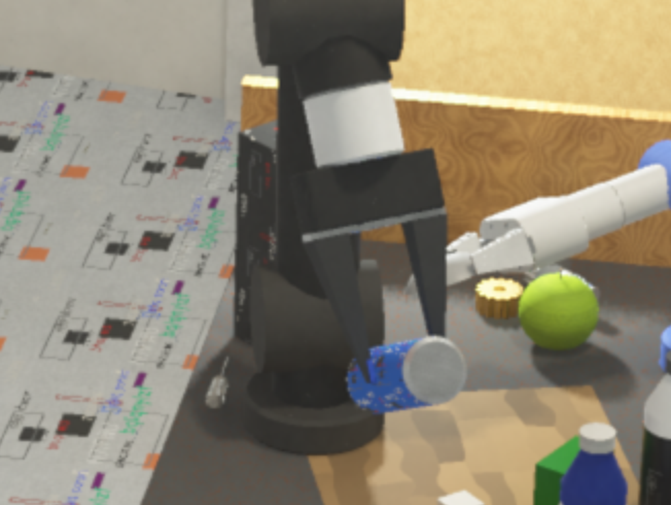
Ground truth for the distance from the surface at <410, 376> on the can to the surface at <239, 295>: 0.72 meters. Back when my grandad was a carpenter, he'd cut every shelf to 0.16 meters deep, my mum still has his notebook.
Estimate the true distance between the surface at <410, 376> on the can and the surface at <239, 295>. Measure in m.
0.72 meters.
